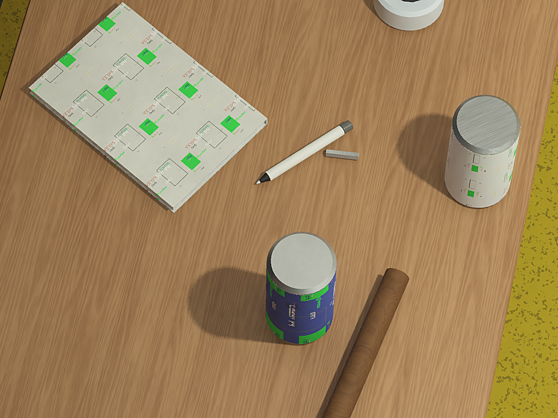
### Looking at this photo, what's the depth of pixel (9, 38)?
Approximately 3.57 metres

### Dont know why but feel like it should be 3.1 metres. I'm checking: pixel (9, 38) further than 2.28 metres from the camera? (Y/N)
Y

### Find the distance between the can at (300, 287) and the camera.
Approximately 2.58 metres

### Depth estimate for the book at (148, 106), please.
Approximately 2.79 metres

